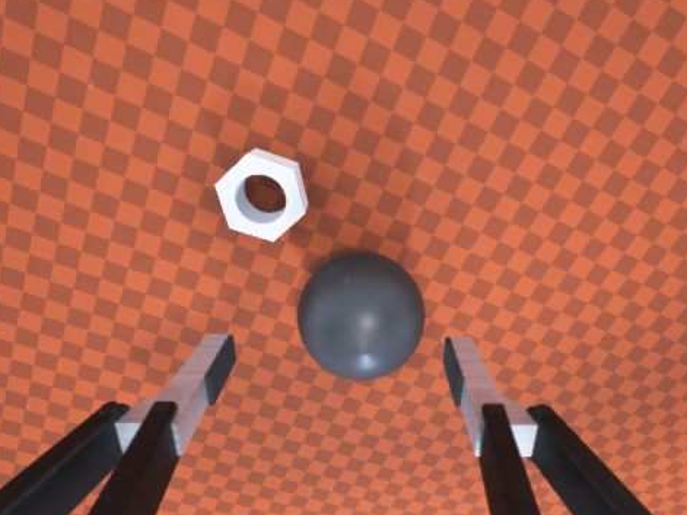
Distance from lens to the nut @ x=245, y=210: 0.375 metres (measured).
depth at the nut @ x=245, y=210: 0.375 metres
